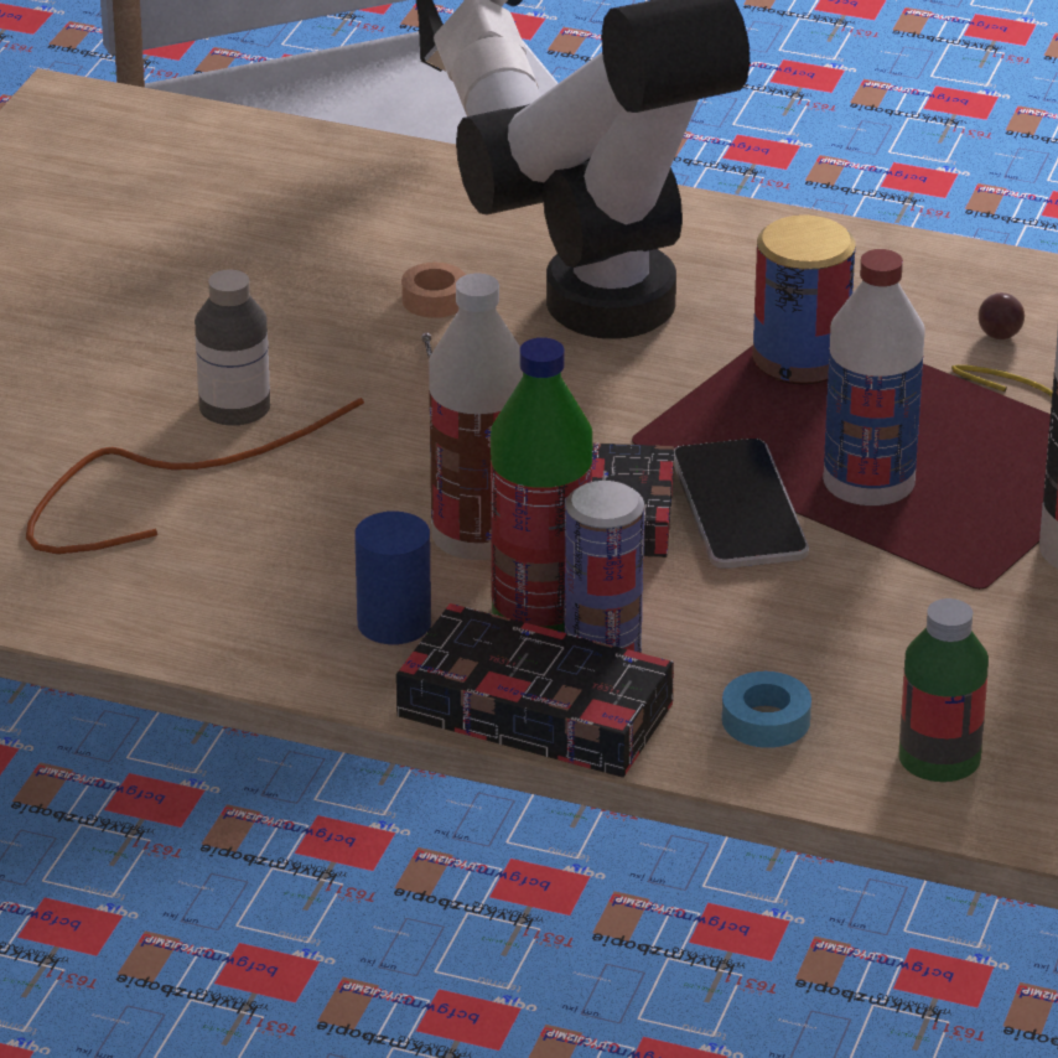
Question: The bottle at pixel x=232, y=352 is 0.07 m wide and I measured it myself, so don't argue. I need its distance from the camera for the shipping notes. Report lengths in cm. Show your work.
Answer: Actual size ~ 7.0 cm (as stated)
Edges: (195, 349), (266, 346)
Size in pixels = sqrt((266 - 195)**2 + (349 - 346)**2) = 71 px
Focal length ~ 4270 px
Depth = focal length * actual size / size in pixels = 4270 * 7.0 / 71 = 421.0 cm
